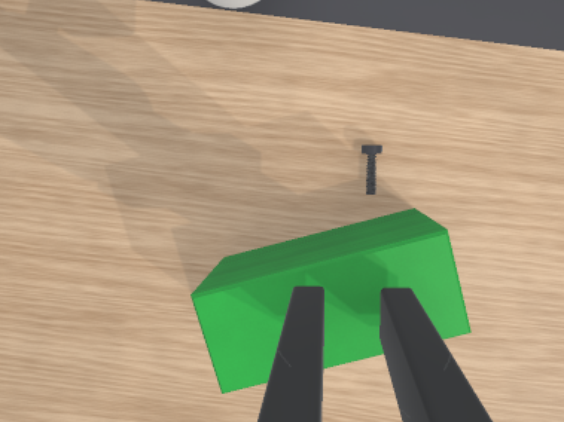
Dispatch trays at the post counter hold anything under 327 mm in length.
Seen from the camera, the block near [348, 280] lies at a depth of 147 mm.
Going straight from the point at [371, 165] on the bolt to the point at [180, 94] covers 114 mm.
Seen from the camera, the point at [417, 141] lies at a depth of 183 mm.
